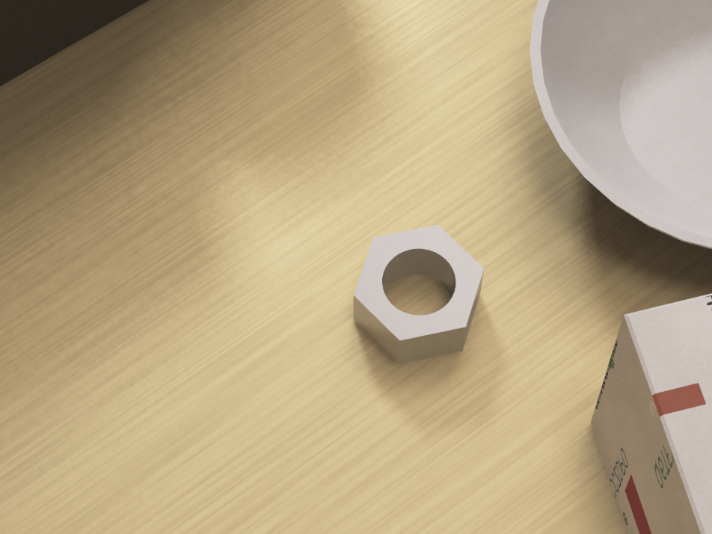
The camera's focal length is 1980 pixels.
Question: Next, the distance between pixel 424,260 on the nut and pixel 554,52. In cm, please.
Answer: 7.1 centimetres

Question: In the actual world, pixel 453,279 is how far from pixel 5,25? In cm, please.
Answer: 14.8 centimetres

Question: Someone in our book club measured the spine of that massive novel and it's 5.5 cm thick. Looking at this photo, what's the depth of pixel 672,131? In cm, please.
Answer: 58.2 centimetres

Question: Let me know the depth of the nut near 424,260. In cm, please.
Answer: 55.7 centimetres

